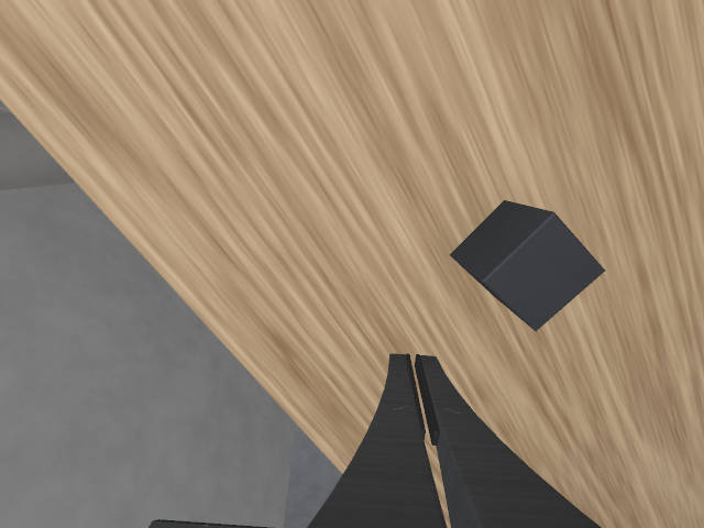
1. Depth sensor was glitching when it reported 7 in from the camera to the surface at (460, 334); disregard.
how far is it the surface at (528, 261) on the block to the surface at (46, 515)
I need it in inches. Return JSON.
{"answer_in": 20.7}
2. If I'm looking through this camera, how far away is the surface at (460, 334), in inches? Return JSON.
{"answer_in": 7.7}
